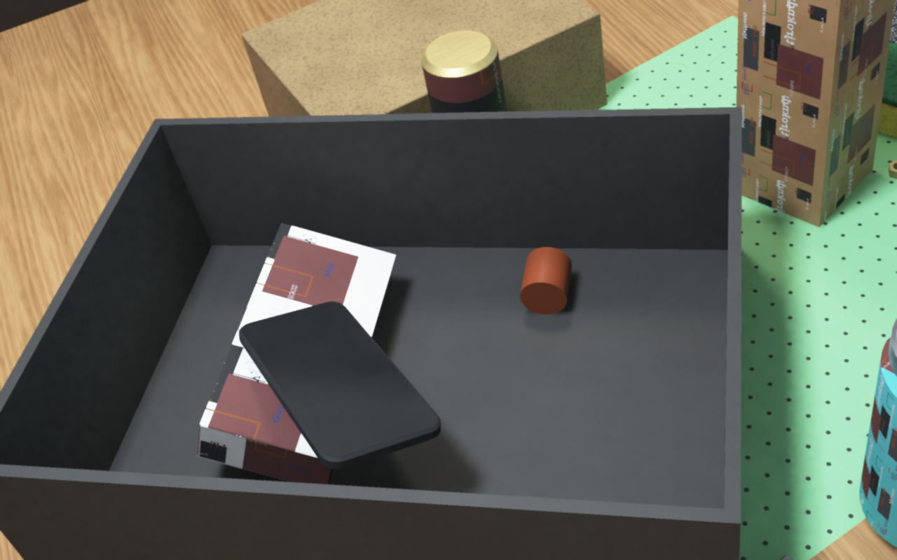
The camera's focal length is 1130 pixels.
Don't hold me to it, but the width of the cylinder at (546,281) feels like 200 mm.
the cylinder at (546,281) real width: 30 mm
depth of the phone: 654 mm
